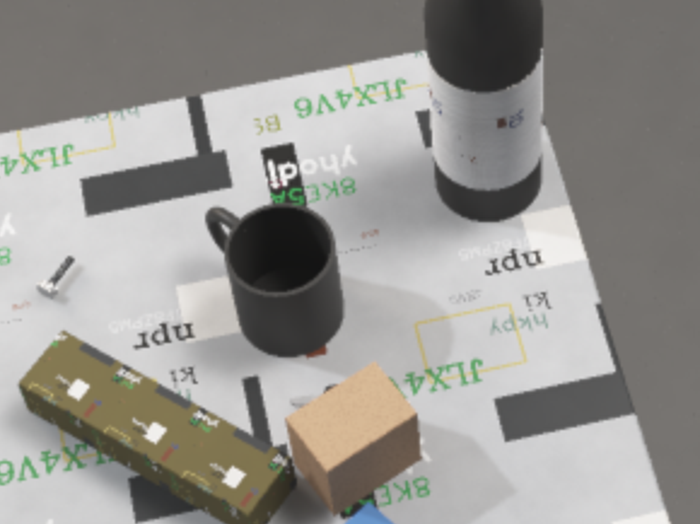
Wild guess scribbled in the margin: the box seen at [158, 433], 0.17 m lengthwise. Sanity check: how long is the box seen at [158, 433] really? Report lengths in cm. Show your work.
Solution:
Distance: about 136.0 cm
Edges: (35, 363), (280, 503)
Size in pixels = sqrt((280 - 35)^2 + (503 - 363)^2) = 282 px
Focal length: about 2110 px
Physical size = distance * size in pixels / focal length = 136.0 * 282 / 2110 = 18.2 cm
